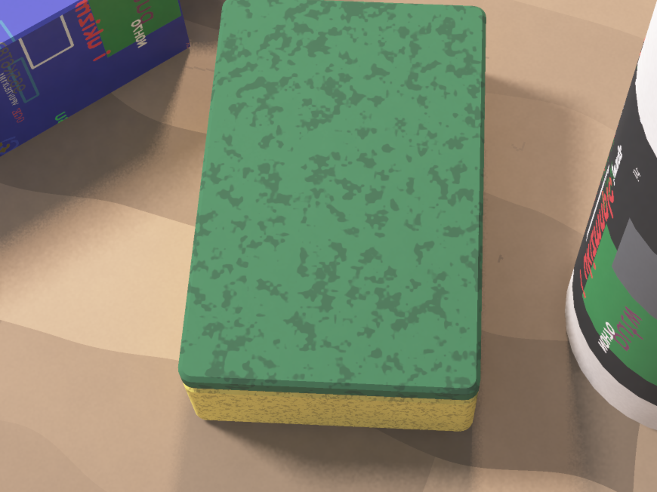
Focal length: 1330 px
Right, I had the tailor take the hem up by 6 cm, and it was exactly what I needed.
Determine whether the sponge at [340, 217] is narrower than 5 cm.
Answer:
no
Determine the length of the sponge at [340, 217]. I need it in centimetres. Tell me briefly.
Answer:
The longest visible dimension of the sponge at [340, 217] is 10 cm.
